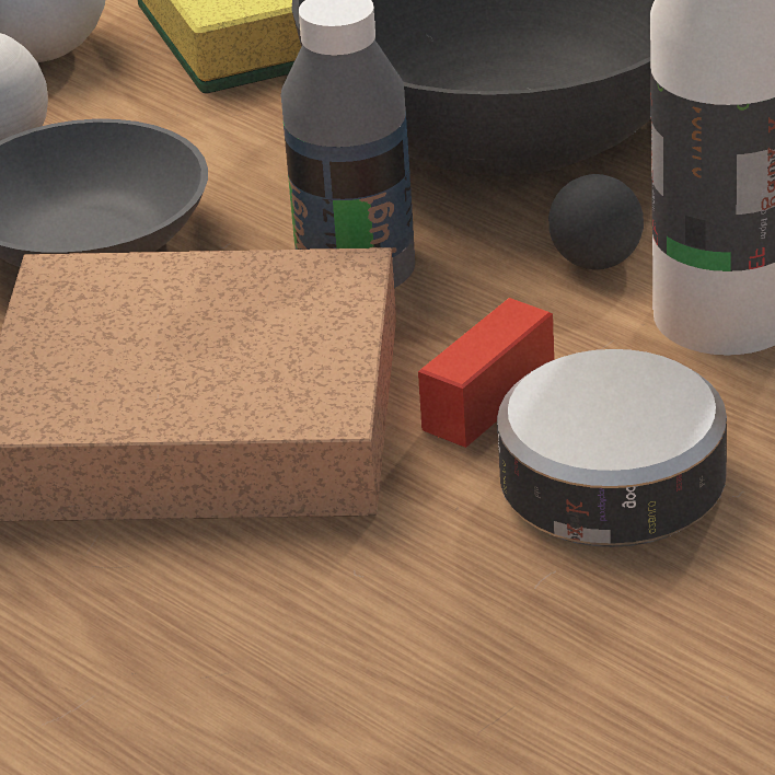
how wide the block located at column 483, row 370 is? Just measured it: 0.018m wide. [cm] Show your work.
Physical size = 1.8 cm, as given
There's nothing to calculate: the width is 1.8 cm.
